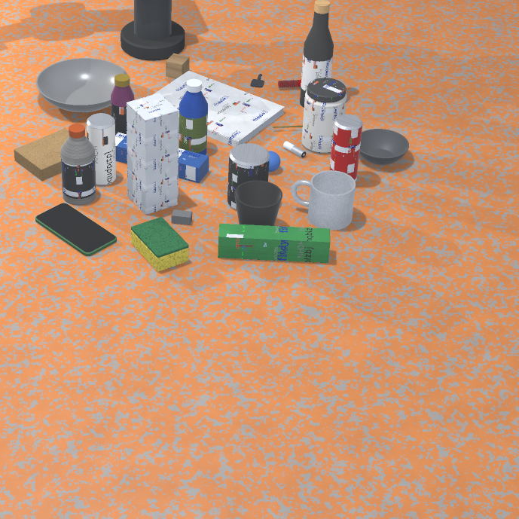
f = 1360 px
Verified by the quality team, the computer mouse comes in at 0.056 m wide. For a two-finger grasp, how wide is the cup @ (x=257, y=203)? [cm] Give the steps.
Distance from the camera ≈ 240.5 cm
Edges: (236, 201), (280, 203)
Apparent size = sqrt((280 - 236)^2 + (203 - 201)^2) = 44 px
Physical size = distance from the camera * apparent size / focal length = 240.5 * 44 / 1360 = 7.8 cm
